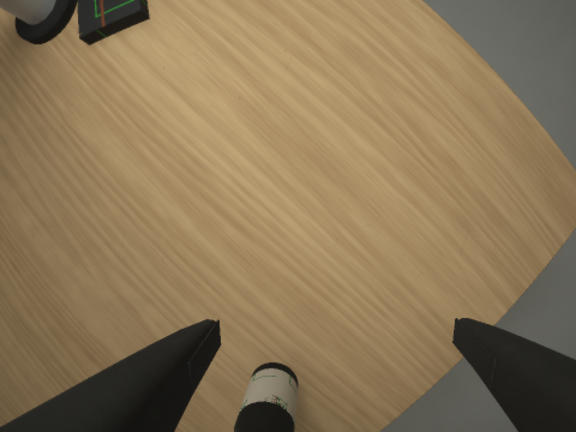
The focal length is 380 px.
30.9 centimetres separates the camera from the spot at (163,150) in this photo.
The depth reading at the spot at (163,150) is 30.9 centimetres.
